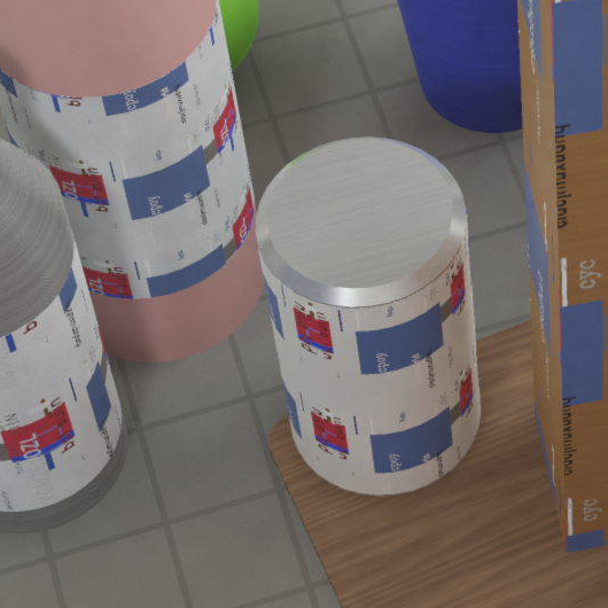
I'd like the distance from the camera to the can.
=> 31.3 inches.
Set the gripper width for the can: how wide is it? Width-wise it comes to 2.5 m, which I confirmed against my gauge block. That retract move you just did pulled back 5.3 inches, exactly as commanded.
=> 2.5 m can't be right. It looks like about 2.5 inches.
